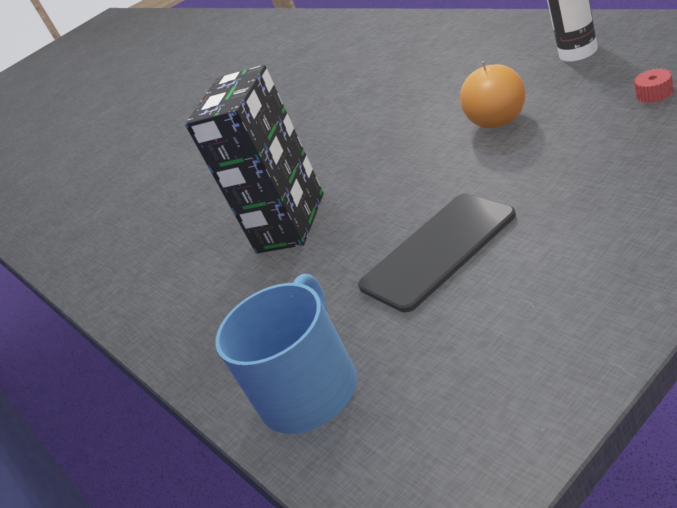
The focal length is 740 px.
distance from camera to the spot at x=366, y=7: 3380 mm
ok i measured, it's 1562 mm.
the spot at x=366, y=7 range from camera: 1562 mm
